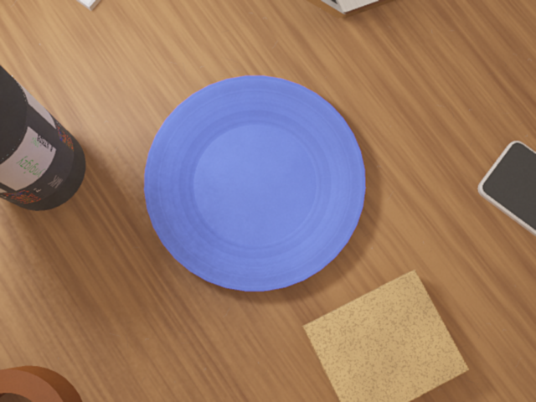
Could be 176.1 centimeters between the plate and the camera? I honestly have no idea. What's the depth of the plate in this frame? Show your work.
Physical size: about 21.0 cm
Endpoints: (144, 182), (364, 182)
Size in the image = 364 - 144 = 220 px
Focal length: about 620 px
Distance from the camera = focal length * physical size / size in the image = 620 * 21.0 / 220 = 59.2 cm
